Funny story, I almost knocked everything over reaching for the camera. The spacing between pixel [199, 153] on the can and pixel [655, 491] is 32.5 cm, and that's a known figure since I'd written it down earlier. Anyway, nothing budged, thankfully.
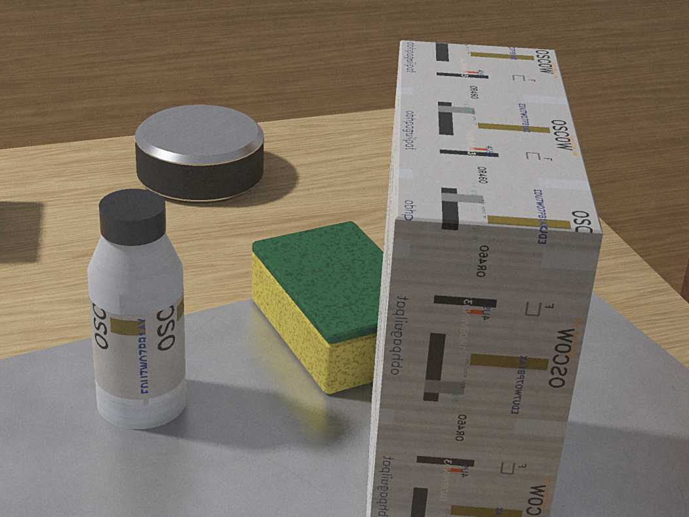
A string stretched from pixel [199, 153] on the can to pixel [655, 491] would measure 32.5 cm.
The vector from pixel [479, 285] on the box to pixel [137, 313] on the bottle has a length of 19.3 cm.
